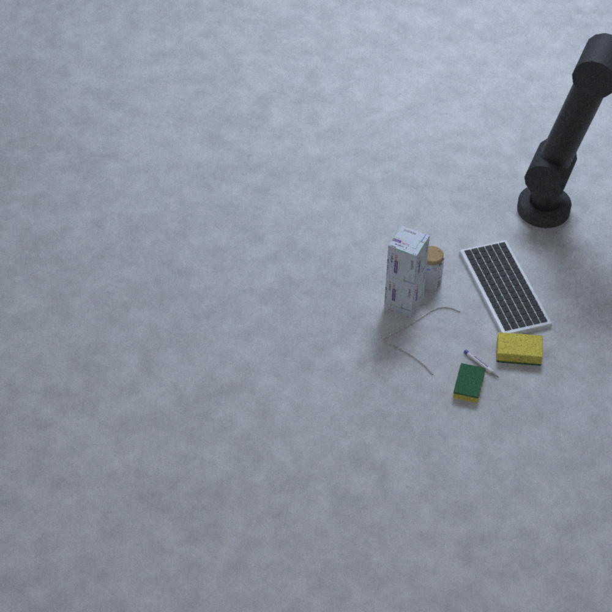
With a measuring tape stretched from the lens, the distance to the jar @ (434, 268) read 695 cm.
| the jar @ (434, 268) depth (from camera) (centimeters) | 695 |
